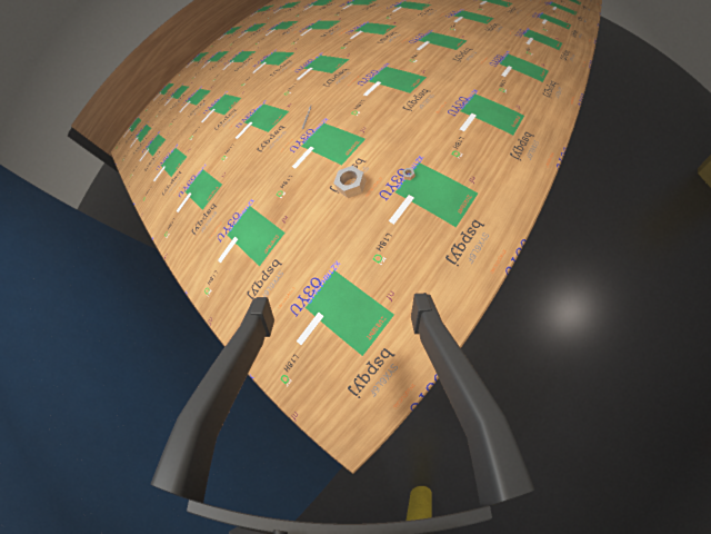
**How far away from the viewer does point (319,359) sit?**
10.8 inches

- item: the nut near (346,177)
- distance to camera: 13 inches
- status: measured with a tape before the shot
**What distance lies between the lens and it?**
13 inches

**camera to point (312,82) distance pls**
16.8 inches

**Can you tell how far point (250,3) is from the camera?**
27.4 inches

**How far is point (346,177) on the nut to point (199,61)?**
34.2 inches

